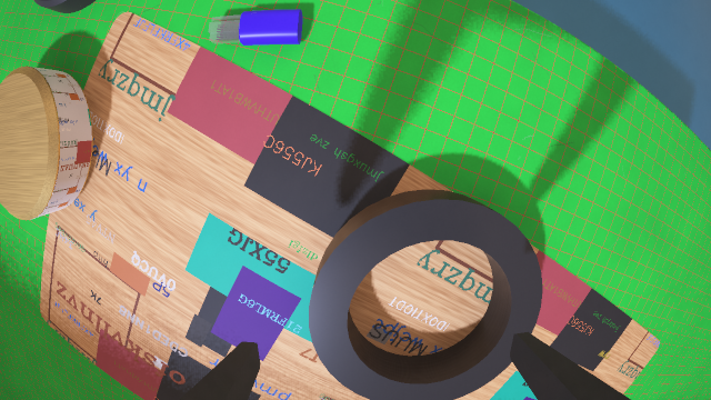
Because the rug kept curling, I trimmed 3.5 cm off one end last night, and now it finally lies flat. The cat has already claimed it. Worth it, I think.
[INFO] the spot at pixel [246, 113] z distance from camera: 14.5 cm.
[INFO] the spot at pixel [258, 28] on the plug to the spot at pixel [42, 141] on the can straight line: 12 cm.
